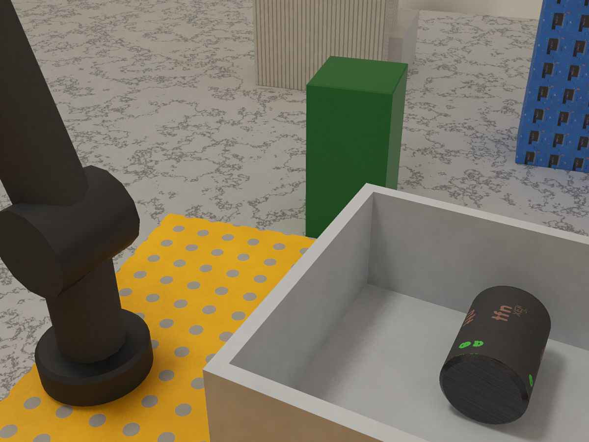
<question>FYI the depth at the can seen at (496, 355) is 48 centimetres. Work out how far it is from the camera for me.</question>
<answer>From what you told me, 48 centimetres.</answer>
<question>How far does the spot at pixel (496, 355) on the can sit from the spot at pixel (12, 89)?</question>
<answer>It comes to 37.4 centimetres.</answer>
